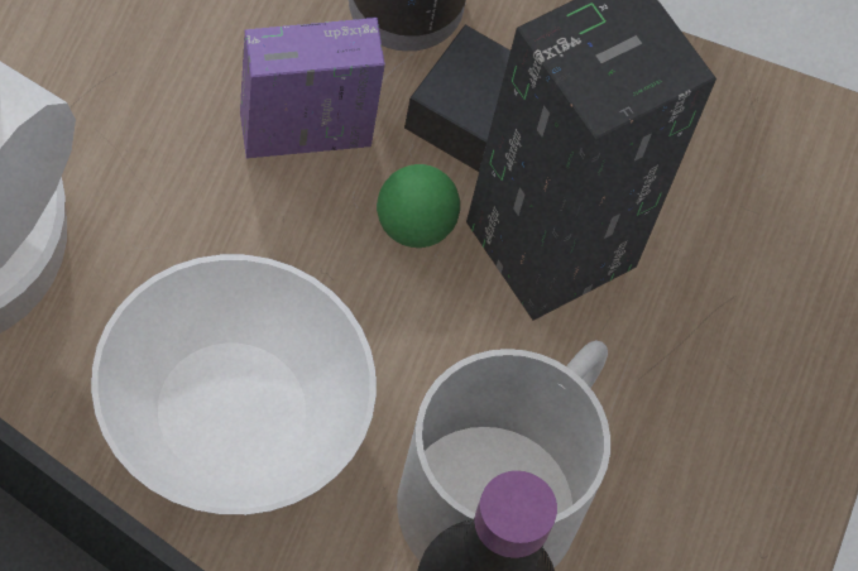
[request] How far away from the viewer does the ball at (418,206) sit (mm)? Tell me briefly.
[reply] Around 1136 mm.
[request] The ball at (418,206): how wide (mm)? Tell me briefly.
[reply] I'd put it at 41 mm.
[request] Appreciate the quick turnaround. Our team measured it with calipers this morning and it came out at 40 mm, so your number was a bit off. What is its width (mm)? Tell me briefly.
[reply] It's 40 mm.
